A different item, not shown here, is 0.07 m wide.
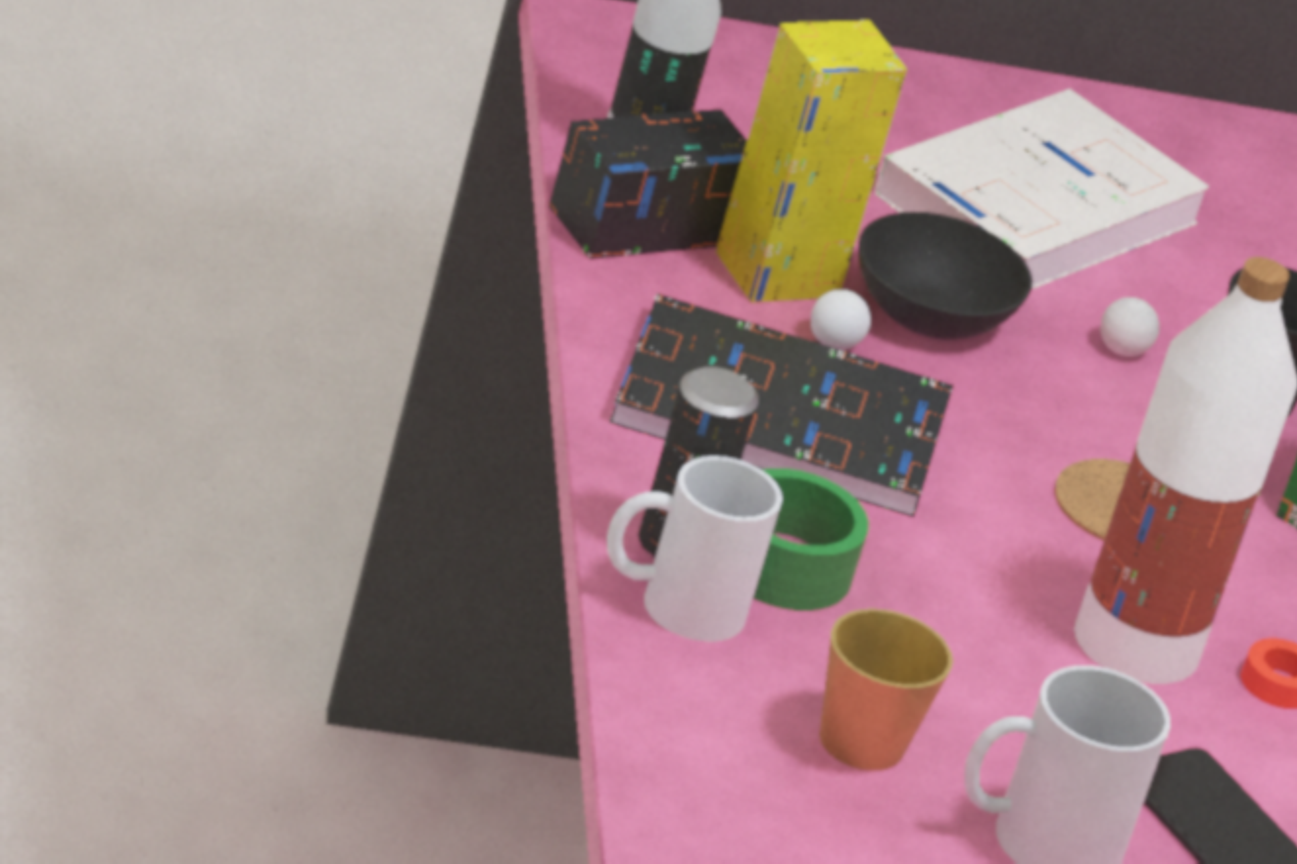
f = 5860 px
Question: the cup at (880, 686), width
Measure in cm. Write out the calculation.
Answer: Distance from the camera ≈ 375.8 cm
Opposite edges: (824, 684), (935, 697)
Apparent size = √((935 − 824)² + (697 − 684)²) = 112 px
True size = distance from the camera × apparent size / focal length = 375.8 × 112 / 5860 = 7.2 cm
